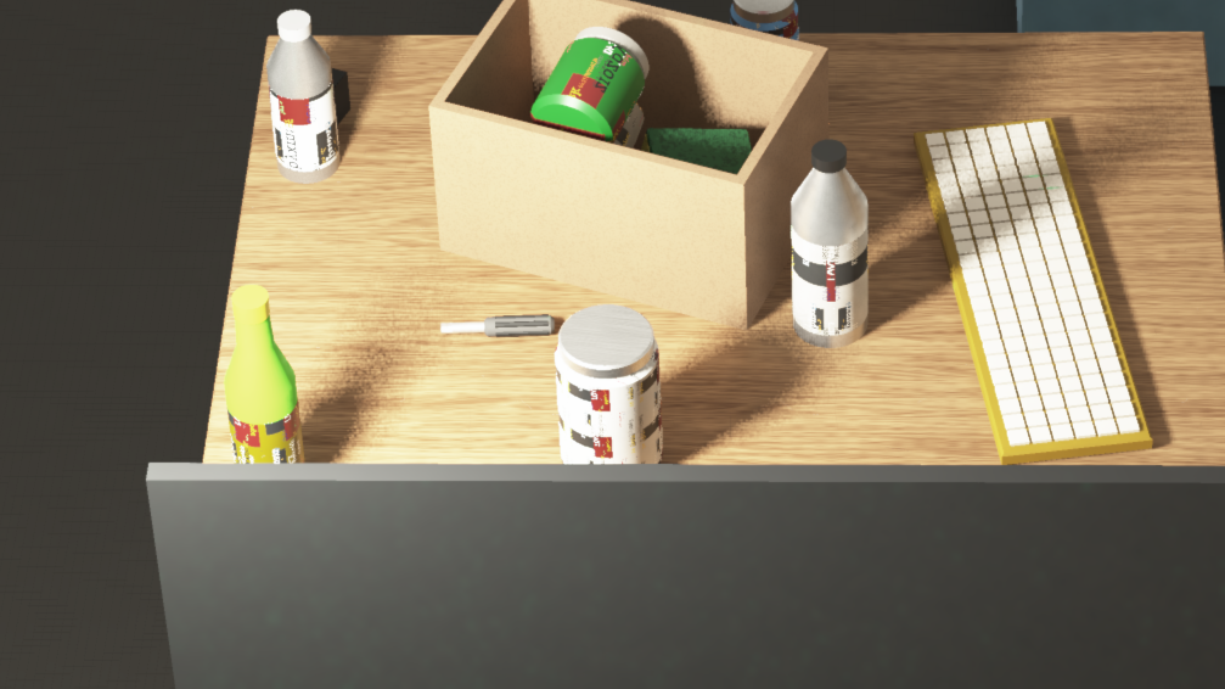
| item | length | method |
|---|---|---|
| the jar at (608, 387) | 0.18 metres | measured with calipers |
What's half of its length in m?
0.09 metres
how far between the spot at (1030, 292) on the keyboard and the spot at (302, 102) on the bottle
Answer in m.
about 0.92 metres
